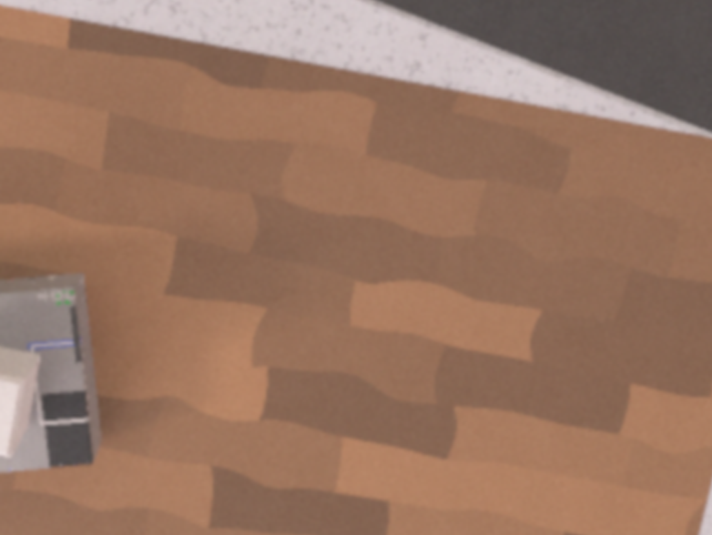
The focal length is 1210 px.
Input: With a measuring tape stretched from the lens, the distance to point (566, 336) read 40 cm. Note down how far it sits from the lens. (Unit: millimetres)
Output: 400 millimetres
